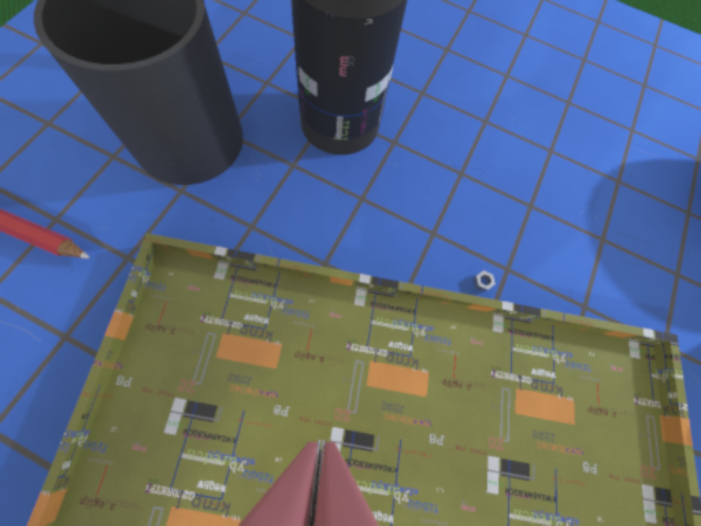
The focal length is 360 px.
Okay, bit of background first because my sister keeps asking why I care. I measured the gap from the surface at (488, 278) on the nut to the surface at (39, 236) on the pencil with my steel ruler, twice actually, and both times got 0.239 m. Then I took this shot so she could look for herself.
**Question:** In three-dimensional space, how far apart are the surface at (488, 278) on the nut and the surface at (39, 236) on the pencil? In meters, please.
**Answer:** 0.239

